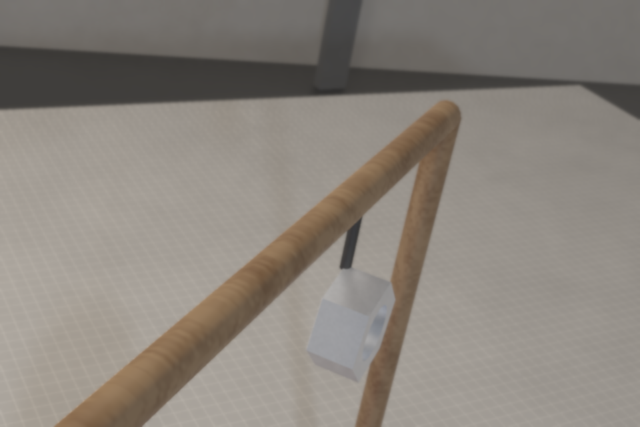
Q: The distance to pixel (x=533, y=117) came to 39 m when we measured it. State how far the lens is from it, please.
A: About 39 inches, going by the photo. Is 39 m a typo?
